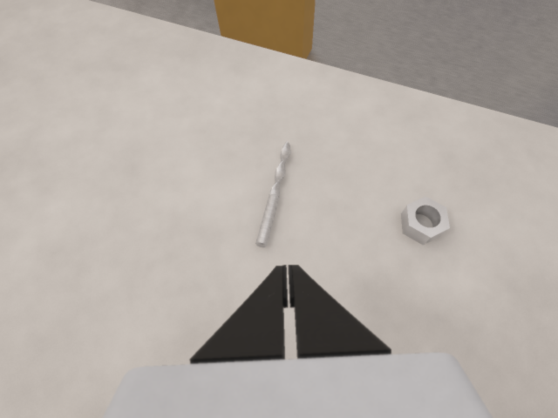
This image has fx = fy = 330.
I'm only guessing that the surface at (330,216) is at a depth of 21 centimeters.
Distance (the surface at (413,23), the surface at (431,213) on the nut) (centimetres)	192
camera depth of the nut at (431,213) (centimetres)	27
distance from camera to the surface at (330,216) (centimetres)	28
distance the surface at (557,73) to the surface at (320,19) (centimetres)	122
